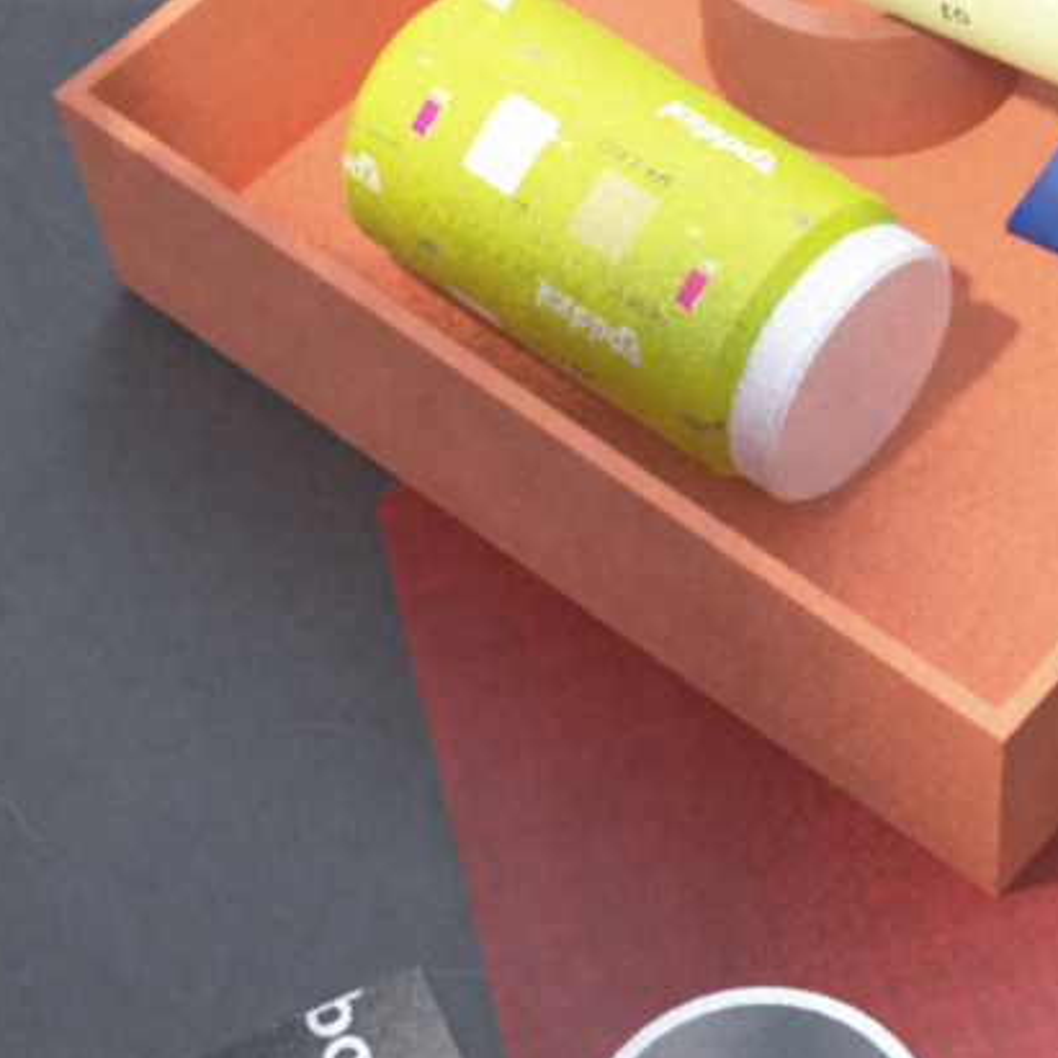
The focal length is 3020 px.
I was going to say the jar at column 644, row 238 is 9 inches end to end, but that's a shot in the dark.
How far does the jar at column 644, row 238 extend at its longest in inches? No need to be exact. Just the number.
6

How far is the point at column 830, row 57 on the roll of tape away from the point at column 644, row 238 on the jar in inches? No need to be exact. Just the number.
4

